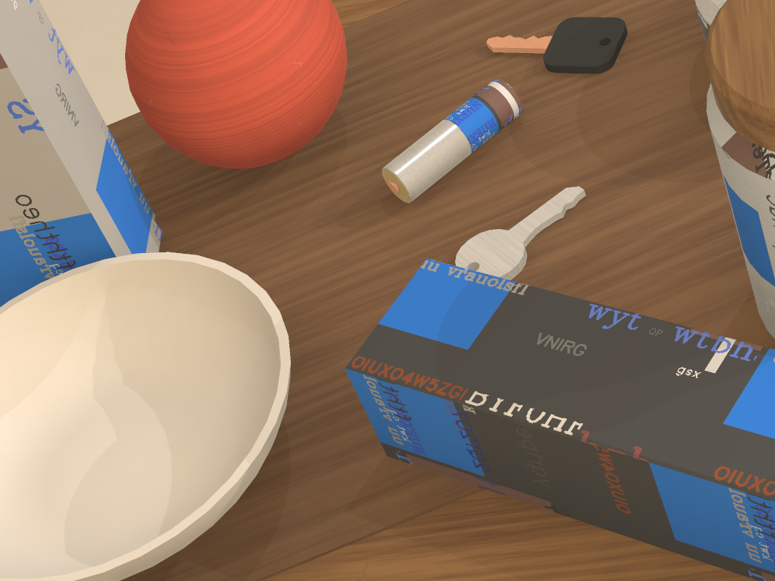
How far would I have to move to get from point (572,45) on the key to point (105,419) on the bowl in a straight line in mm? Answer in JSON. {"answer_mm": 201}
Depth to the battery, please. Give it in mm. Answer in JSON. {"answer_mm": 654}
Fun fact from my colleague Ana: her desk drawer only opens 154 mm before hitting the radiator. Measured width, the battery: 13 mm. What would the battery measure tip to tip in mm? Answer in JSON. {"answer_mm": 48}
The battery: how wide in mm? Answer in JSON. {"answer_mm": 13}
